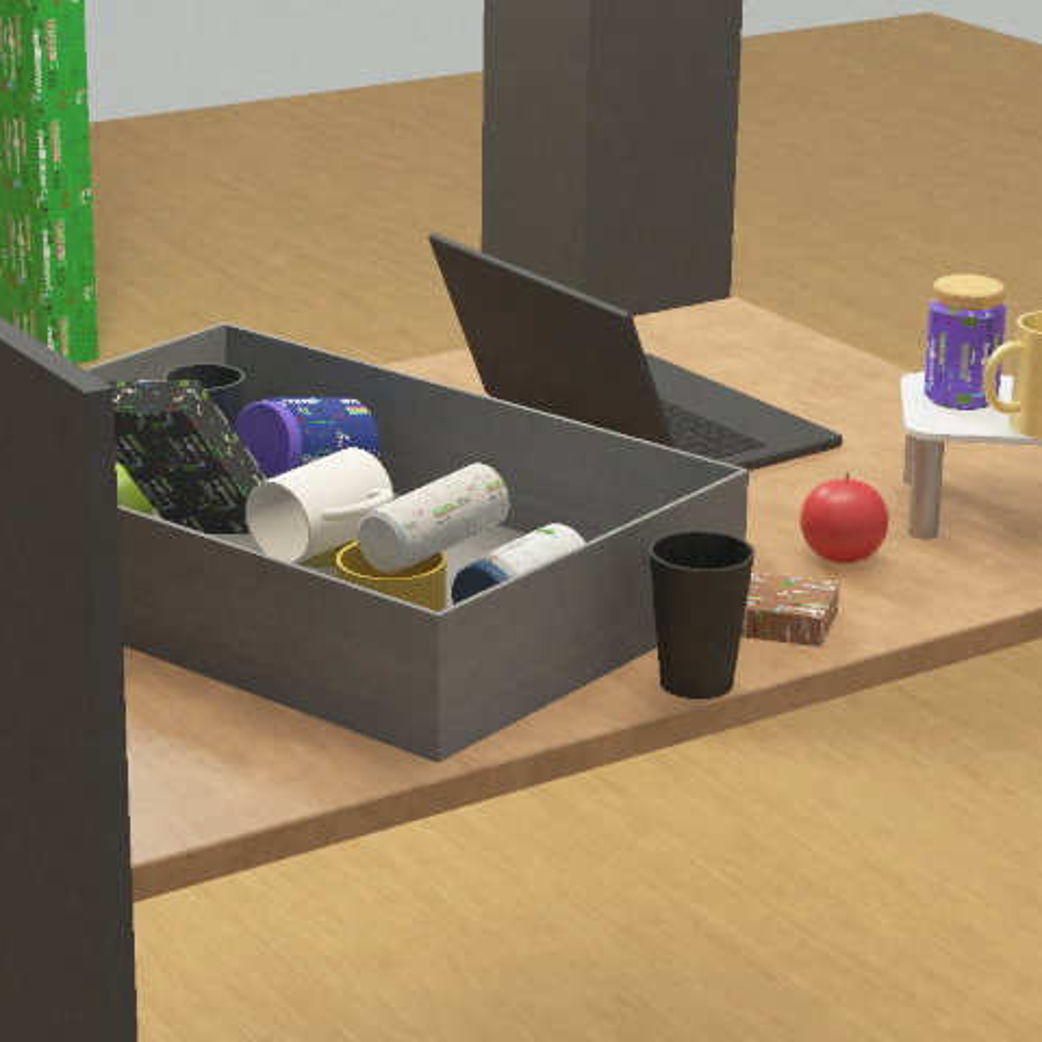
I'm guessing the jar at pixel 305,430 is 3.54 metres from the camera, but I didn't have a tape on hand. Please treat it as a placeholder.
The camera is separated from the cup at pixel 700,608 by 2.32 metres.
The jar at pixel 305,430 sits 2.61 metres from the camera.
